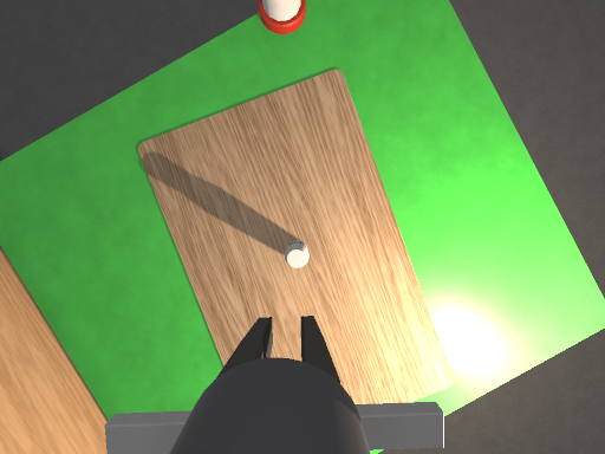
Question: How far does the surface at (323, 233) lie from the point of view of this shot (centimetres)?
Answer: 52.8

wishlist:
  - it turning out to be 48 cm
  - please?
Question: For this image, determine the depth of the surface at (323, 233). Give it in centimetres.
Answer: 52.8

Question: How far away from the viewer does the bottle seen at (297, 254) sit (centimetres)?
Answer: 42.7

